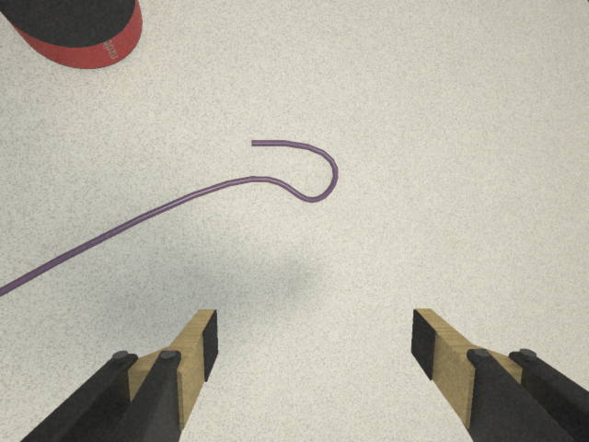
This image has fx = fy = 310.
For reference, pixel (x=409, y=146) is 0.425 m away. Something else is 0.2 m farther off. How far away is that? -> 0.625 m
